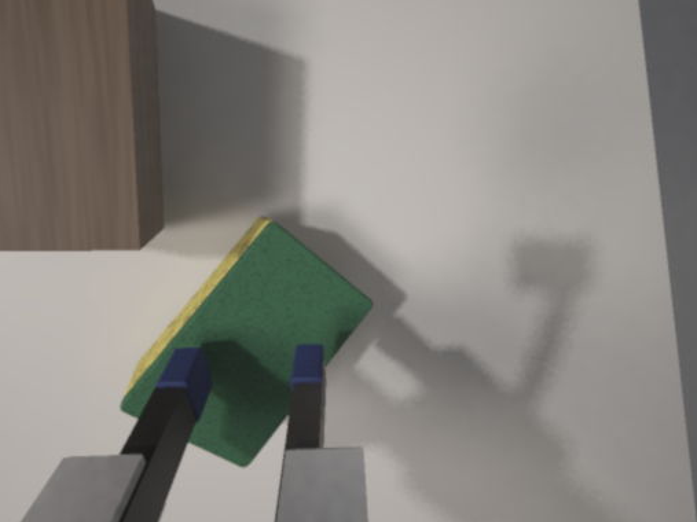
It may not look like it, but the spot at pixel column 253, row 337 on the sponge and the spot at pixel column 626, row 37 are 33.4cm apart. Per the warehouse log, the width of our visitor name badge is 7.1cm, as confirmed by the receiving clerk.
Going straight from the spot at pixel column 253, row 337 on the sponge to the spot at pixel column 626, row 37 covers 33.4cm.
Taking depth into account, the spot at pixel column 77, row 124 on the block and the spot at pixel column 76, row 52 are 2cm apart.
